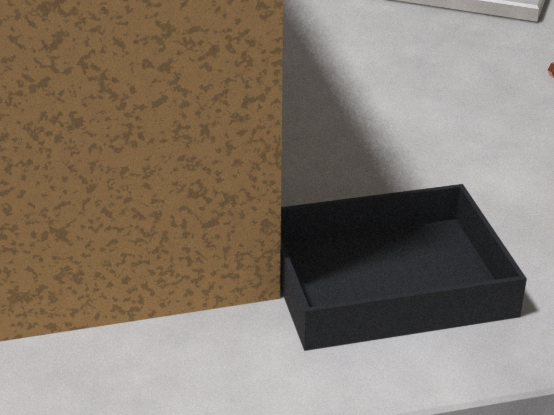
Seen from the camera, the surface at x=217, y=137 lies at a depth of 50.1cm.
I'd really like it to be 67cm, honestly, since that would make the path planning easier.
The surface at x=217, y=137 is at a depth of 50.1cm.
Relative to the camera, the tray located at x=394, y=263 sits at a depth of 58.3cm.
